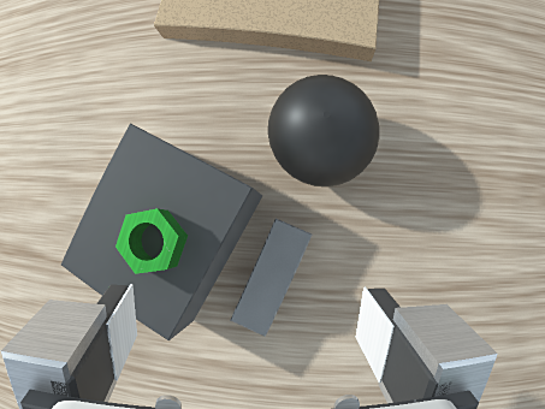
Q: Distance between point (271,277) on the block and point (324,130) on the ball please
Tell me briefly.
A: 9.9 cm or so.
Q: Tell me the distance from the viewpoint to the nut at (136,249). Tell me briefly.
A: About 20 cm.
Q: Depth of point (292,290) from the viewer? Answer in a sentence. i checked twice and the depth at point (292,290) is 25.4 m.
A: About 25.4 cm, going by the photo. Is 25.4 m a typo?
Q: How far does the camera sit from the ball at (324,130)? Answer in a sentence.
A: The ball at (324,130) sits about 19.2 cm away.
